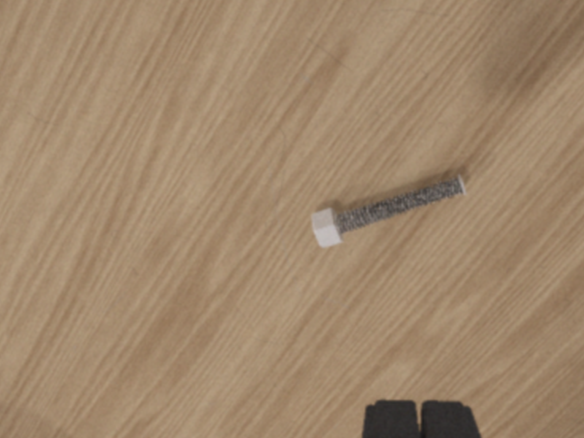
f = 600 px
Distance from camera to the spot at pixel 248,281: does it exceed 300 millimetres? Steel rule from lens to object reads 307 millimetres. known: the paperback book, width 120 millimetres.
Yes.
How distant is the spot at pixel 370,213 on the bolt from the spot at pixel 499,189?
62 millimetres.
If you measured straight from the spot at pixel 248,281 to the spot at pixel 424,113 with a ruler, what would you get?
120 millimetres.
